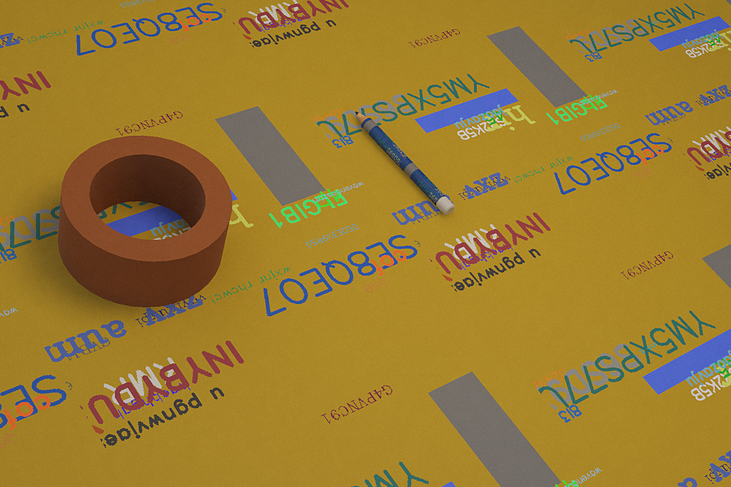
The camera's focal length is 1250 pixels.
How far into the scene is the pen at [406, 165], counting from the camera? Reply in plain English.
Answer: Looks like 37.7 in.
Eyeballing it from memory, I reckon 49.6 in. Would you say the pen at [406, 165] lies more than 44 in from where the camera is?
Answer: no
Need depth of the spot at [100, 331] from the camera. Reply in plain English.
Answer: Approximately 31.8 in.
